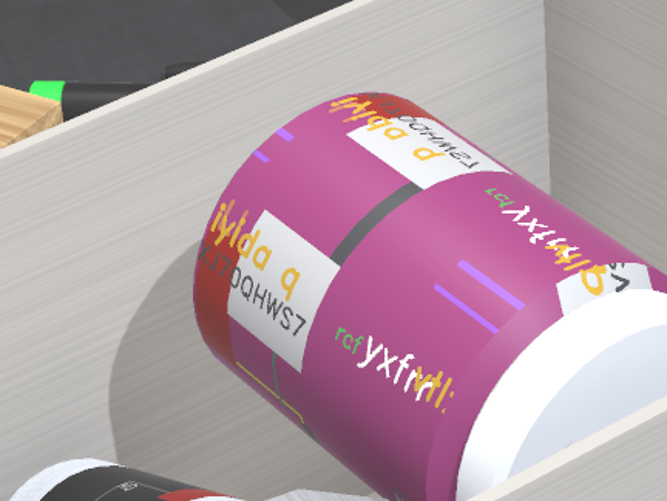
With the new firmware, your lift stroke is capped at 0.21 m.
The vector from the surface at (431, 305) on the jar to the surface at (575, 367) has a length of 0.04 m.
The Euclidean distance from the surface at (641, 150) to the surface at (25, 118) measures 0.26 m.
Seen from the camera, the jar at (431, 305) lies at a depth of 0.698 m.
